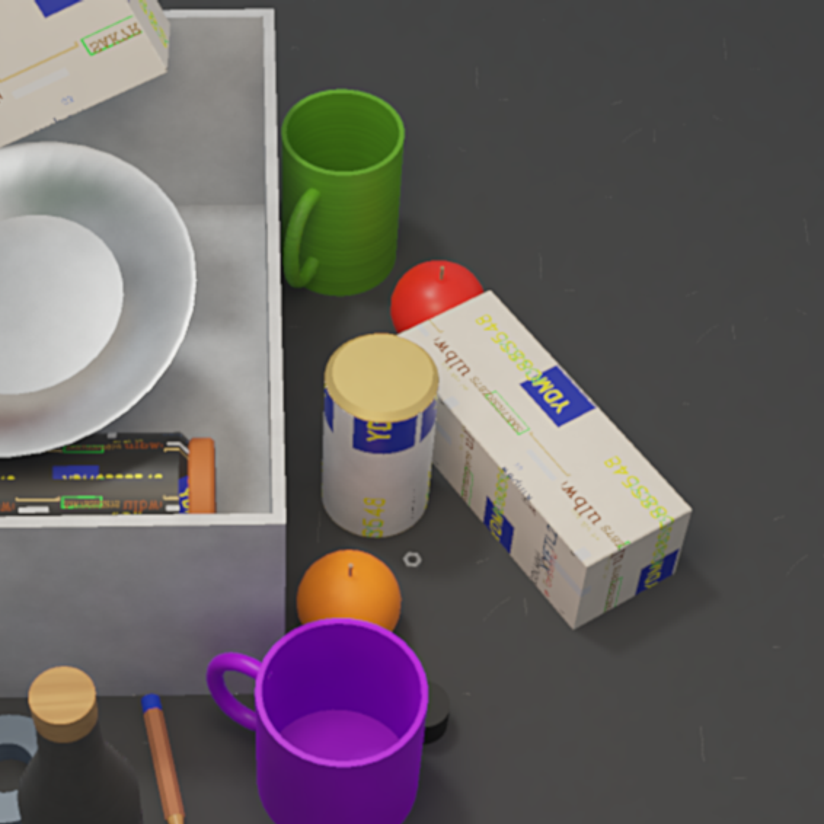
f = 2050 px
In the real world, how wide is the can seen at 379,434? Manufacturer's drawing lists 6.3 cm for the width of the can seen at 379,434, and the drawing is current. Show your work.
True size = 6.3 cm (as stated)
Answer: 6.3 cm
